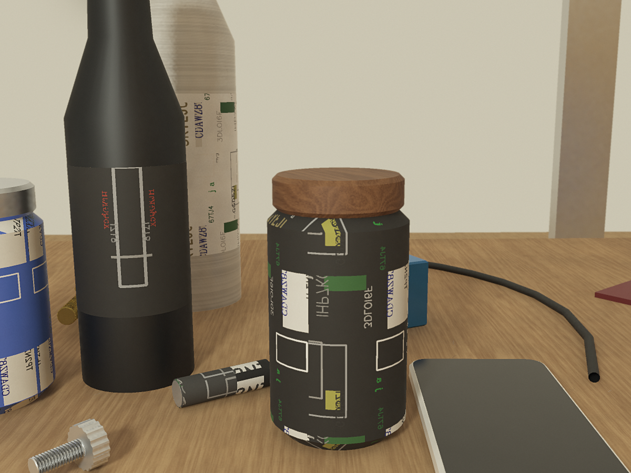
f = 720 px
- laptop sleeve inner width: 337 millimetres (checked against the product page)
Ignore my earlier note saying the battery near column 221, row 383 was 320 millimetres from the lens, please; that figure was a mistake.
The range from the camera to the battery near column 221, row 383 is 352 millimetres.
